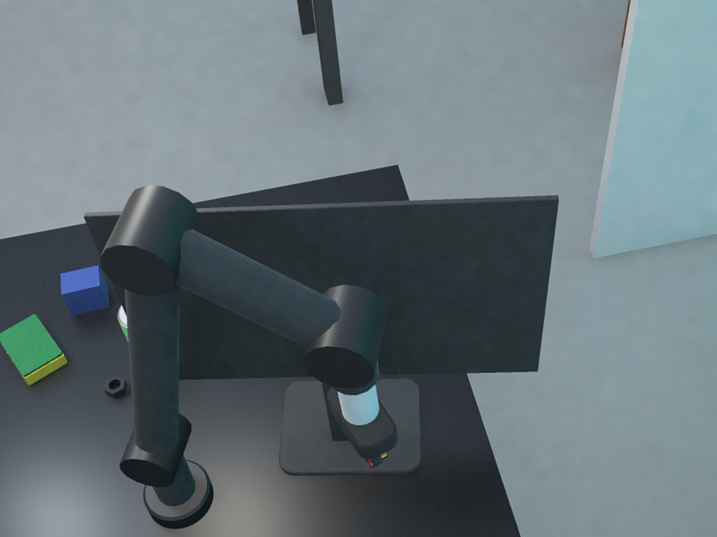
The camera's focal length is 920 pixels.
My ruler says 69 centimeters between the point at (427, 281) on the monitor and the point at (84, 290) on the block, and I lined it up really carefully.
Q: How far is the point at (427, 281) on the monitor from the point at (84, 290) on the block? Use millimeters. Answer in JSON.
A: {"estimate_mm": 690}
